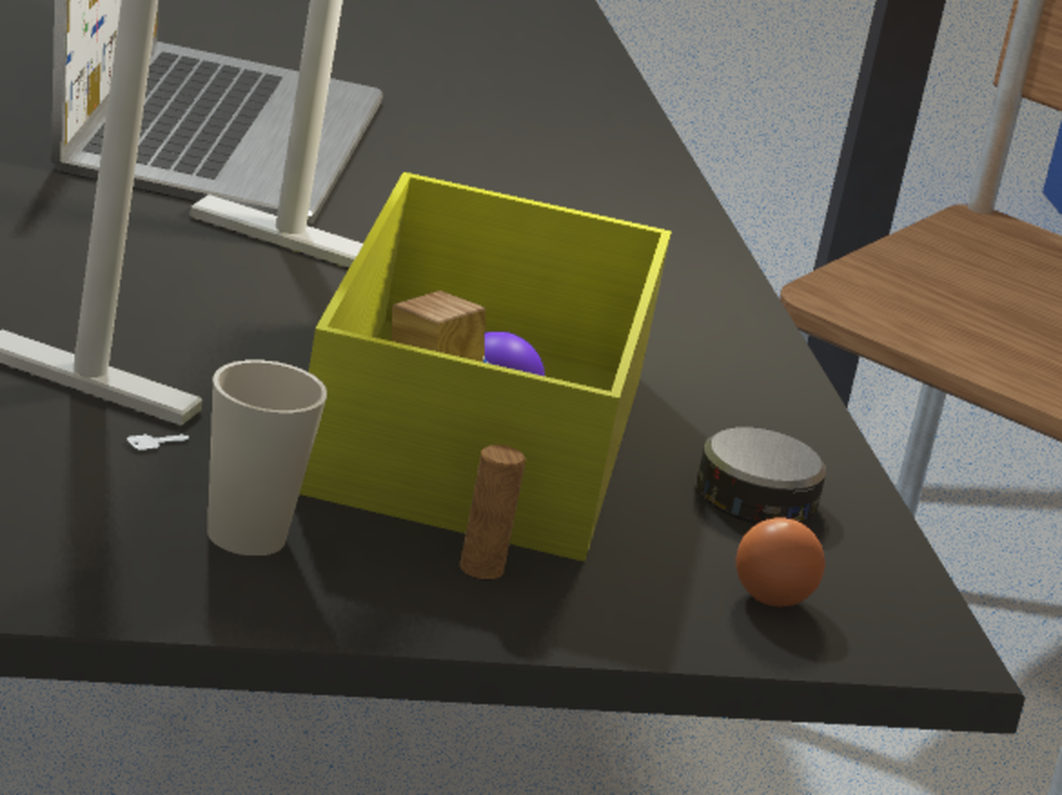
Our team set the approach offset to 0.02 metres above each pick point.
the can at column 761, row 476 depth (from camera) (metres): 2.08
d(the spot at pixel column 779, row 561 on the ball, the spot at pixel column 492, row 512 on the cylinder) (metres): 0.19
